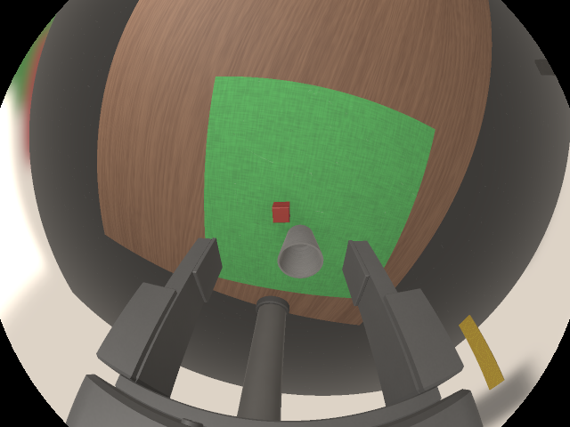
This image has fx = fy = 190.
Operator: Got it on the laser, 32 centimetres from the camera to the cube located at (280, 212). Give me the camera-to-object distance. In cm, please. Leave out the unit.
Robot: 32
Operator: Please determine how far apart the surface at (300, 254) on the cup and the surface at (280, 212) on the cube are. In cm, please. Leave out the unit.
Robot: 9.8
